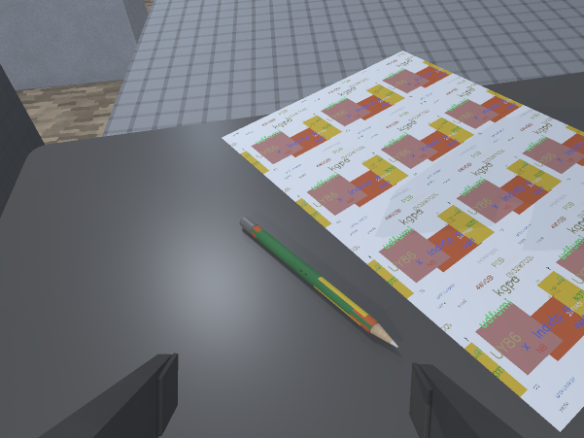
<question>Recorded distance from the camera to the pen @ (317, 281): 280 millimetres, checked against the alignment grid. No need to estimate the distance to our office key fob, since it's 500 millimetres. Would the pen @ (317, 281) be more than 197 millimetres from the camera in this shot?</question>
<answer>Yes.</answer>
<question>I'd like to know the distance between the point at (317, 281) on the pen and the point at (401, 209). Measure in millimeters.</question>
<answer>87 millimetres</answer>
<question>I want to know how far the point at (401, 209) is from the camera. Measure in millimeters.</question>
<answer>The depth is 326 millimetres.</answer>
